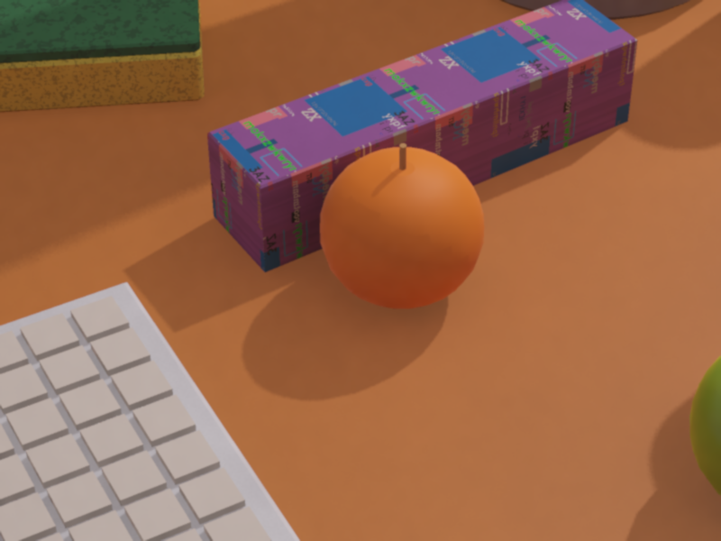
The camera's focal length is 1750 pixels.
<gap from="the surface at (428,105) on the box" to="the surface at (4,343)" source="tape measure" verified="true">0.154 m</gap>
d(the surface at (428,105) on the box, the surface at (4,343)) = 0.154 m
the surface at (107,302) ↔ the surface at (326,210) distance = 0.071 m
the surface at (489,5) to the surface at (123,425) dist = 0.259 m
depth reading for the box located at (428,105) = 0.558 m
